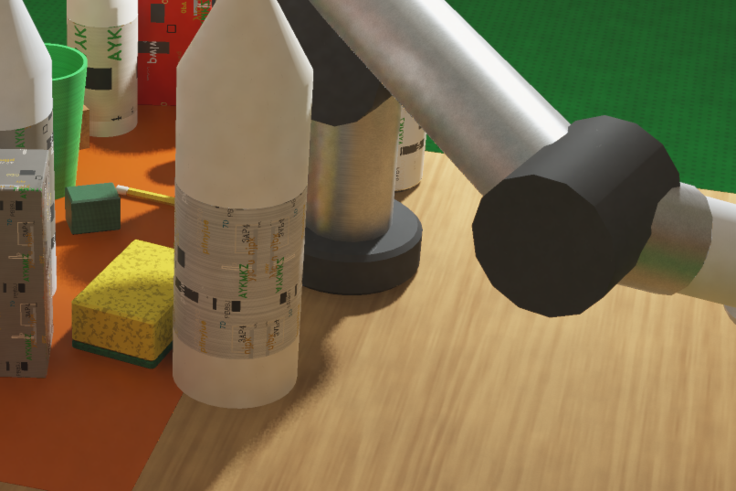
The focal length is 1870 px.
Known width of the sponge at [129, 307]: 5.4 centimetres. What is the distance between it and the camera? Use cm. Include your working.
True size ≈ 5.4 cm (as stated)
Edge pixels: (71, 303), (173, 304)
Apparent size = sqrt((173 - 71)^2 + (304 - 303)^2) = 102 px
Depth = focal length * true size / apparent size = 1870 * 5.4 / 102 = 99.0 cm
